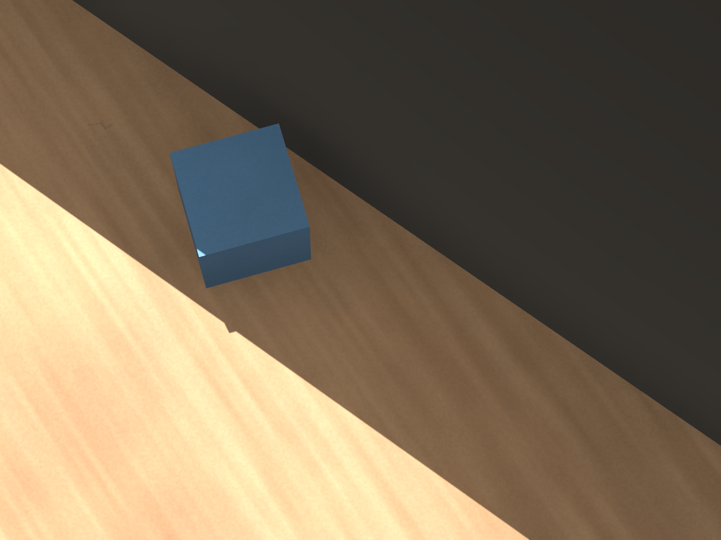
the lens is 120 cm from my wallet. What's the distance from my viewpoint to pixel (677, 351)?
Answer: 45.5 cm
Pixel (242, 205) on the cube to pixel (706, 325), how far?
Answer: 11.9 cm
